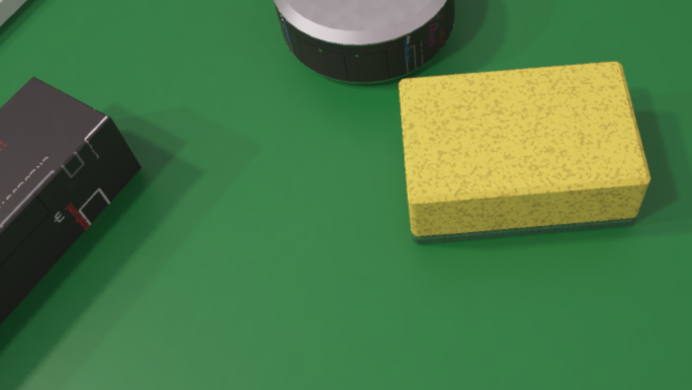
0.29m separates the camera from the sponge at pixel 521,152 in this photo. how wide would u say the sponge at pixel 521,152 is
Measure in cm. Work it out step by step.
Distance = 29.0 cm (from the question)
Endpoints: (404, 162), (640, 142)
Apparent span = sqrt((640 - 404)^2 + (162 - 142)^2) = 237 px
Focal length: about 820 px
Physical span = distance * apparent span / focal length = 29.0 * 237 / 820 = 8.4 cm
